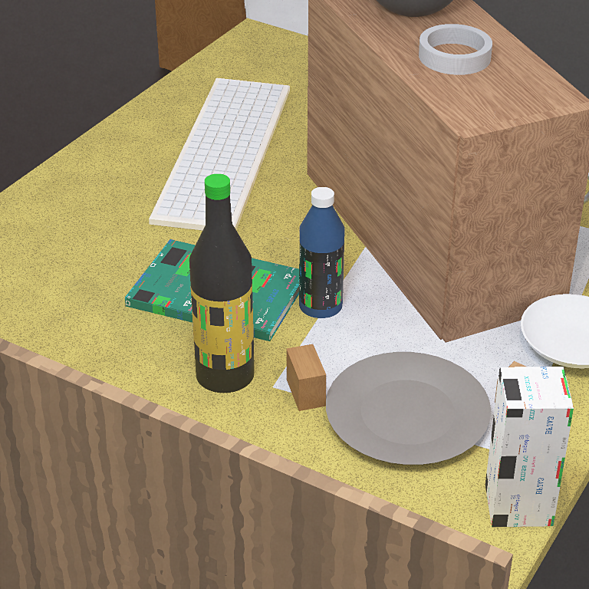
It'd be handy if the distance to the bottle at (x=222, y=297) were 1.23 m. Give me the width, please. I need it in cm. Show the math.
Depth ~ 165.8 cm
Edge pixels: (190, 284), (251, 281)
Size in pixels = sqrt((251 - 190)**2 + (284 - 281)**2) = 61 px
Focal length ~ 1360 px
Physical size = depth * size in pixels / focal length = 165.8 * 61 / 1360 = 7.4 cm
